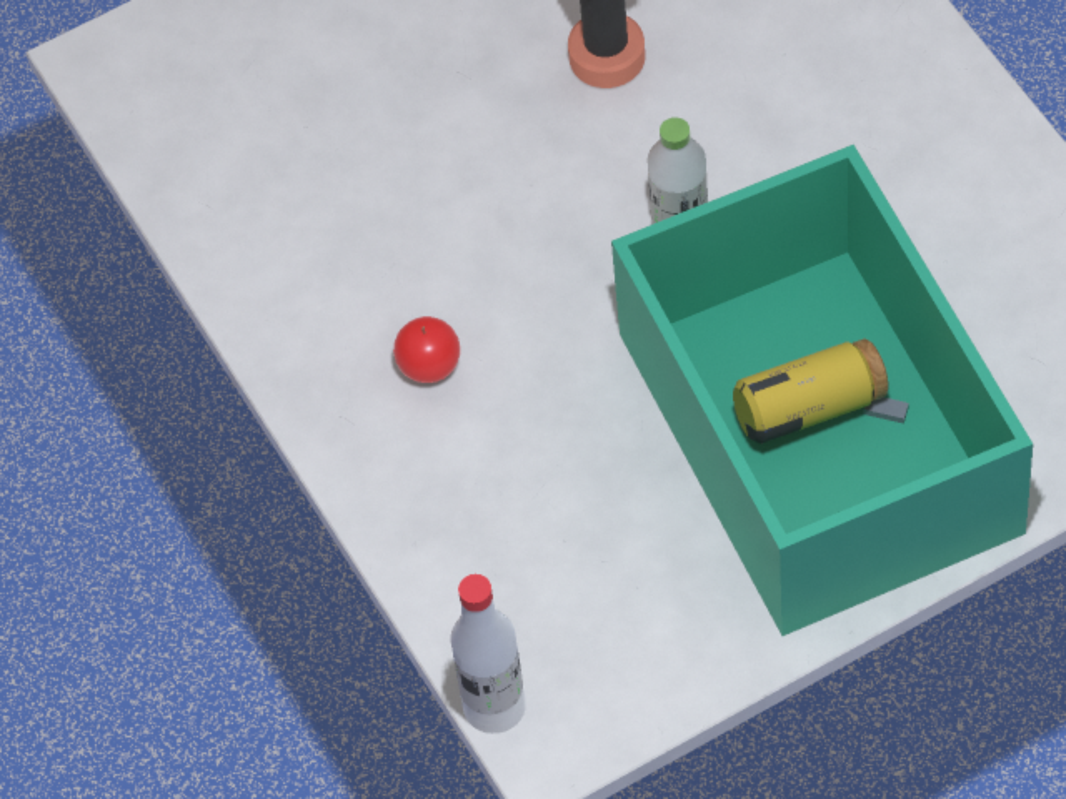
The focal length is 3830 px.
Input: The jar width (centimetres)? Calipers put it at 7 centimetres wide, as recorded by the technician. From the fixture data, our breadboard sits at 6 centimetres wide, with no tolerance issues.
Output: 7
